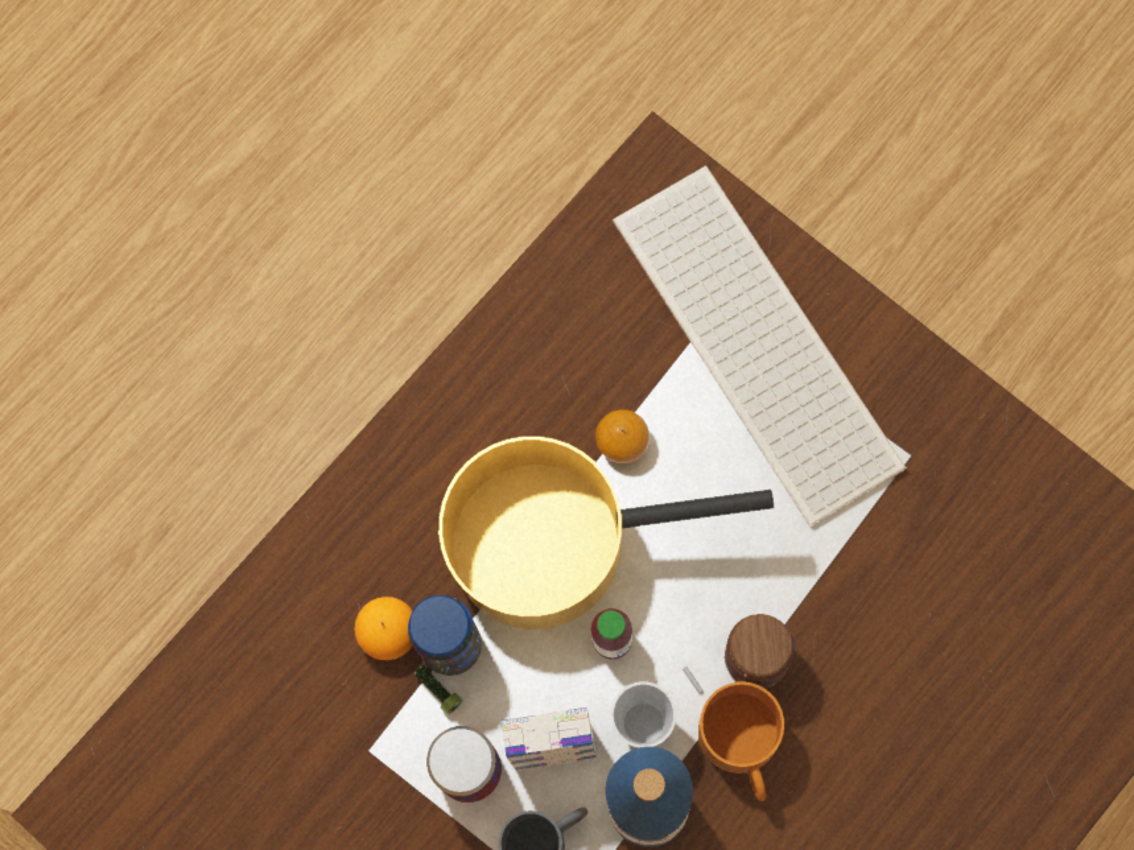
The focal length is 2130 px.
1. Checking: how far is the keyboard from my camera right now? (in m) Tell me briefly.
The depth is 2.48 m.
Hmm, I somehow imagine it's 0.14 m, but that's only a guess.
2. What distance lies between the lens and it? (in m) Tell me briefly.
Somewhere near 2.48 m.
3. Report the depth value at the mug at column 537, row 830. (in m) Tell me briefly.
2.35 m, roughly.
